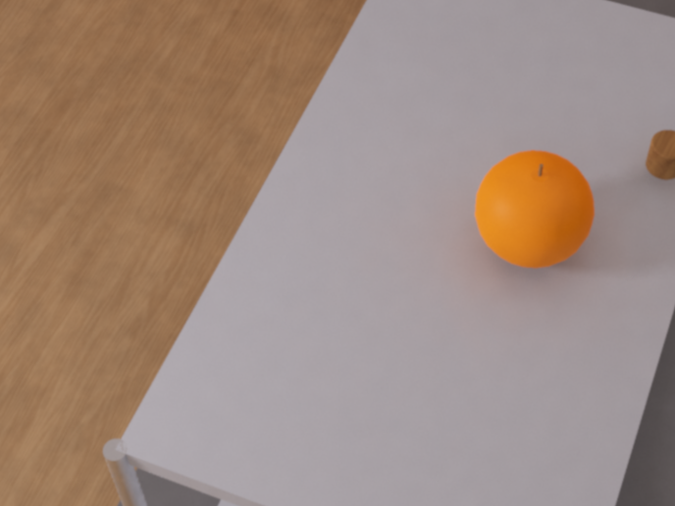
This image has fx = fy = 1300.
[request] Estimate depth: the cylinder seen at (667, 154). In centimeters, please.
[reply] It's roughly 88.7 cm from the lens.
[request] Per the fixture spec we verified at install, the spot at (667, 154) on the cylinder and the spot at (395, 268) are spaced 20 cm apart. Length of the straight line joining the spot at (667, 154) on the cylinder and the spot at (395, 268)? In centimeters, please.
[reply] No need to estimate: it's 20 cm.
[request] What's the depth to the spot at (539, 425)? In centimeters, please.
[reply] The depth is 78.1 cm.
